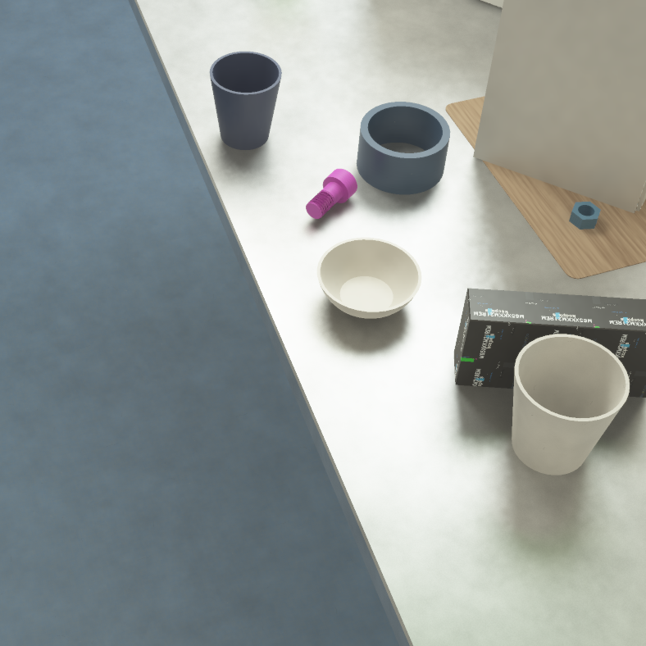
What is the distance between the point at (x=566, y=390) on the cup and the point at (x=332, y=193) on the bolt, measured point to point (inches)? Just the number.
12.5
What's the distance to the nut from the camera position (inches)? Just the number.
47.8
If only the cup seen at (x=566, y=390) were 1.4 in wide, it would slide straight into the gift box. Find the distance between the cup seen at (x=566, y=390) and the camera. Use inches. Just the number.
40
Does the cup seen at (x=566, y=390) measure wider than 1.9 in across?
Yep.
